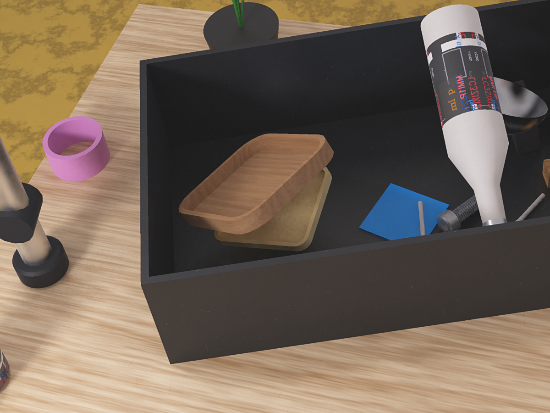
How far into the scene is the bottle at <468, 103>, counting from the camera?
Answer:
approximately 1.28 m
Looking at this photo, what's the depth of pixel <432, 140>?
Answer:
approximately 1.53 m
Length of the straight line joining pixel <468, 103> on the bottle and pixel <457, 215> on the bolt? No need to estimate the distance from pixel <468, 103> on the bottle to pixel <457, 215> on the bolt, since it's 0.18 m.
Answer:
0.18 m
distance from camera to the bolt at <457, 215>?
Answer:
approximately 1.37 m
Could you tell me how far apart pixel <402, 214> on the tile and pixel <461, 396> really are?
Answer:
approximately 0.29 m
